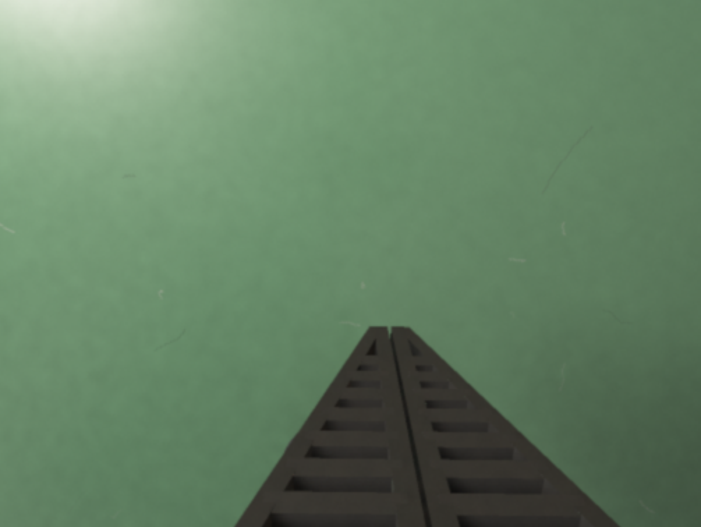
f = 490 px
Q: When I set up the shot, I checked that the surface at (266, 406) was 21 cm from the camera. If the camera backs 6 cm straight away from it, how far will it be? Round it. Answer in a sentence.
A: Going by the figure you gave, it's 27 cm.
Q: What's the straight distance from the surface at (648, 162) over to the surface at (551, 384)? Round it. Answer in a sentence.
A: It comes to 9 cm.
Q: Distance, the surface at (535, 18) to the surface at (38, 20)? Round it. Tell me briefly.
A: 16 cm
